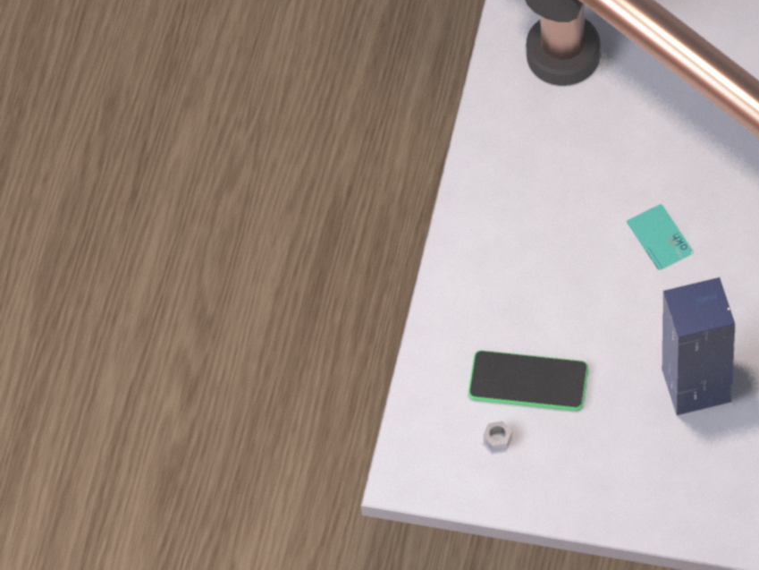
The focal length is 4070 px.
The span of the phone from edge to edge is 0.07 m.
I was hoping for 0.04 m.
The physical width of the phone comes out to 0.07 m.
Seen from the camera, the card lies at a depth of 5.25 m.
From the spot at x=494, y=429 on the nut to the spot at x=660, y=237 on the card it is 0.35 m.
